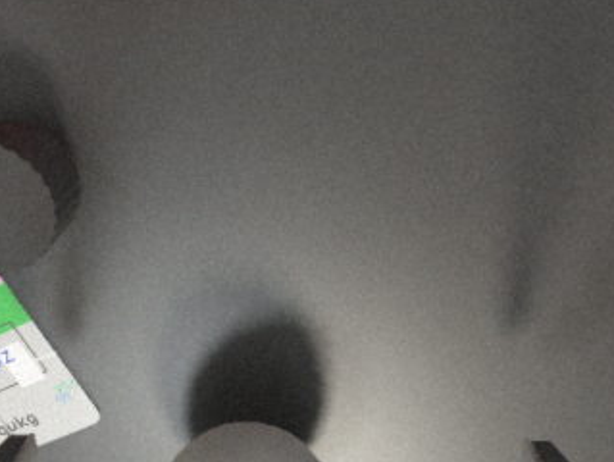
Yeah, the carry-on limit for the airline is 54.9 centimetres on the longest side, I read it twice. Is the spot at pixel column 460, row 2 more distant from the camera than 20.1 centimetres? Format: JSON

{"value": false}

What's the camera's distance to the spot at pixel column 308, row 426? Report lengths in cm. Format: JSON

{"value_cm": 16.9}

